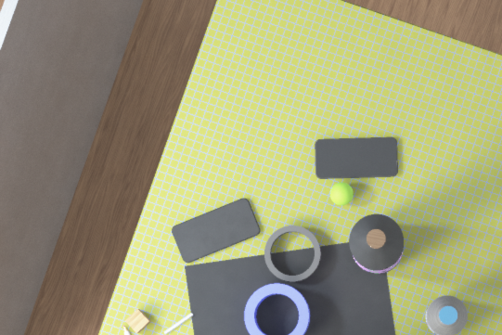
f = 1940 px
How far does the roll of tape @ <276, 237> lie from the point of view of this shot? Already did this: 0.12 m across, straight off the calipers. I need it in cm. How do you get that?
Physical size = 12.0 cm (as stated)
Edge pixels: (264, 253), (320, 253)
Size in the image = 320 - 264 = 56 px
Depth = focal length · physical size / size in the image = 1940 · 12.0 / 56 = 415.7 cm
